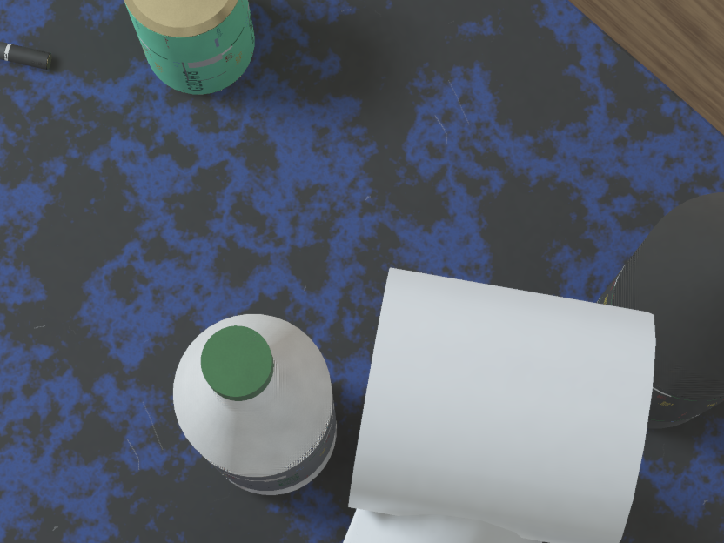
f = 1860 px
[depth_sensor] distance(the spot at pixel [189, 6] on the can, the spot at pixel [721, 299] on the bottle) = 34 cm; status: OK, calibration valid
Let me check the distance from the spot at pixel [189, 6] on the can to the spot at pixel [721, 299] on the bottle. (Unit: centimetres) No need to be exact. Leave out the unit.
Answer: 34
